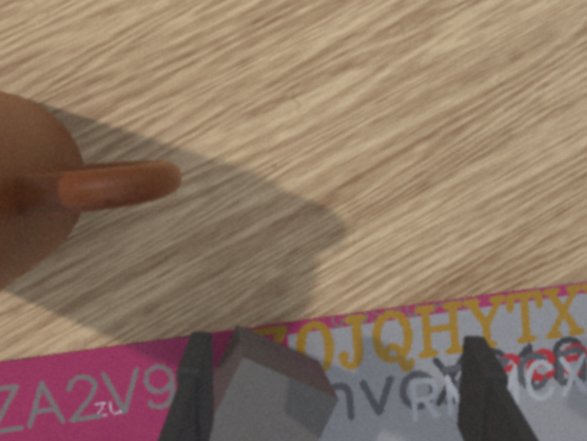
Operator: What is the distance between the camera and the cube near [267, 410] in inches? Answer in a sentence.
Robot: It's roughly 8.2 inches from the lens.
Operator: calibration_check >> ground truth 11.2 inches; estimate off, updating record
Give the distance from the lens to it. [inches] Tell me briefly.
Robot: According to the information above, 11.2 inches.
